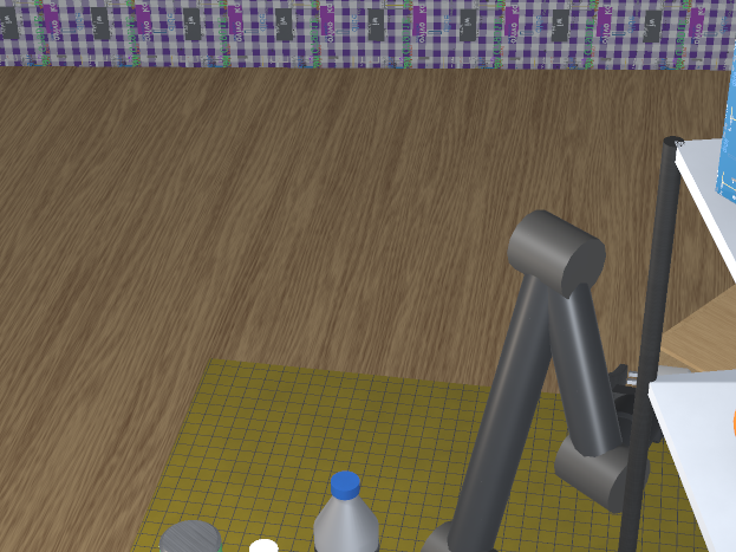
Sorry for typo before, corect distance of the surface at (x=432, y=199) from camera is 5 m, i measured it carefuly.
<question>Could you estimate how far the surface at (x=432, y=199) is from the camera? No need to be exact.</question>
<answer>5 m</answer>
